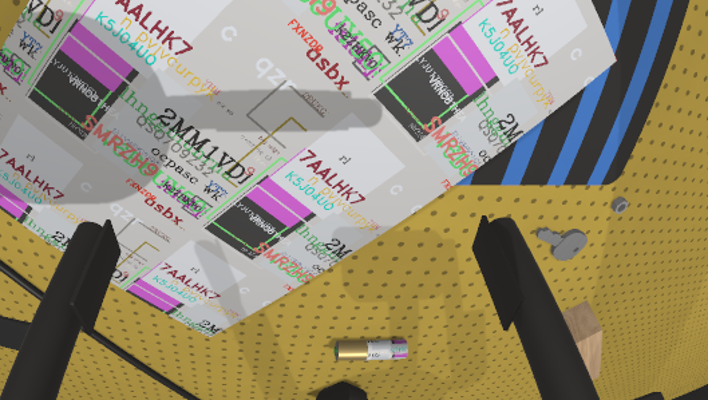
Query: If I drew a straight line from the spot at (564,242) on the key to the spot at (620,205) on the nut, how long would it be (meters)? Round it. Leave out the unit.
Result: 0.04
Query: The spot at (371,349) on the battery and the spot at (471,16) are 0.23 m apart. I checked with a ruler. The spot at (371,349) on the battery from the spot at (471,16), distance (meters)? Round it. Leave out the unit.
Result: 0.23
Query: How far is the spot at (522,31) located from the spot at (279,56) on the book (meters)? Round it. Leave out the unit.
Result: 0.09
